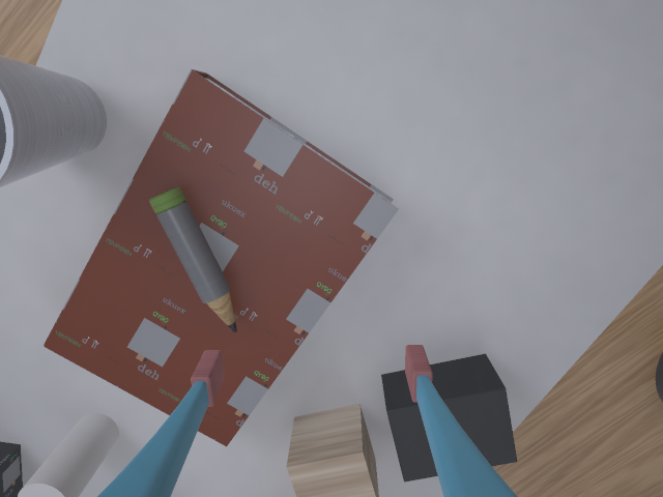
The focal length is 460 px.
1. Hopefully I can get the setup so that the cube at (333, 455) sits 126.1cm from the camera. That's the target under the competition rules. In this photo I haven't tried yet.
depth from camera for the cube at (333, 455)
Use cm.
28.8
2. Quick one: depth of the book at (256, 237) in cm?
26.5
